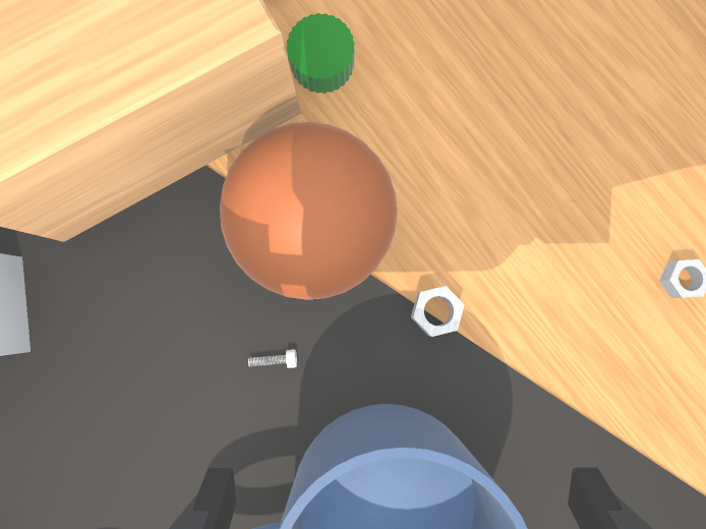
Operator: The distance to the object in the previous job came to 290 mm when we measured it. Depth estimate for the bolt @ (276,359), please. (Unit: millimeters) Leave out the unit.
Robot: 241
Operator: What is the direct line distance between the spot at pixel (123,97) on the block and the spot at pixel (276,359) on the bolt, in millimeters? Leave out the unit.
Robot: 118
